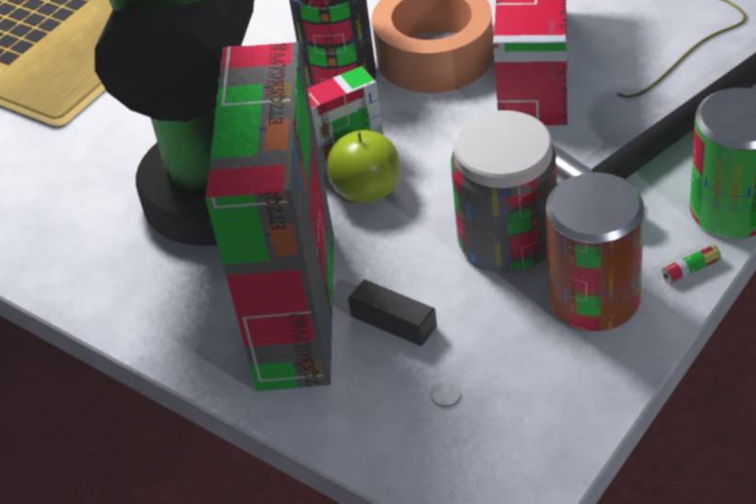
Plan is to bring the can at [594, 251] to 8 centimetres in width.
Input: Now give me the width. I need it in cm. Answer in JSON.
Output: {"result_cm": 7.1}
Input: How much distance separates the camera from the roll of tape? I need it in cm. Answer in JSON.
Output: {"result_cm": 137.5}
